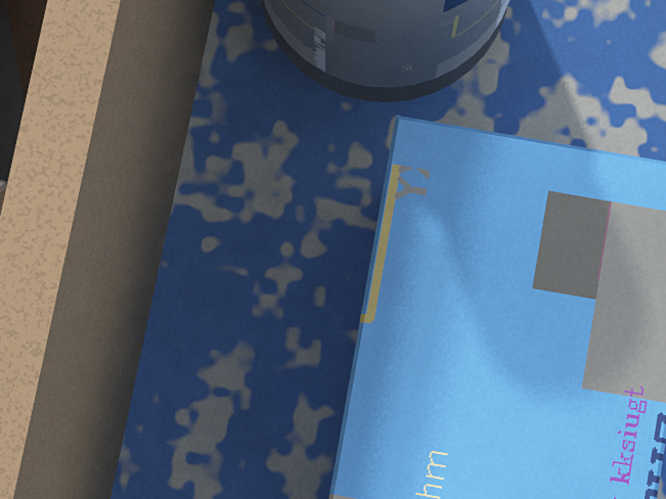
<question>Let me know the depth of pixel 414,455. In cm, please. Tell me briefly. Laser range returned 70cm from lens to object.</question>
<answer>Relative to the camera, pixel 414,455 sits at a depth of 70 cm.</answer>
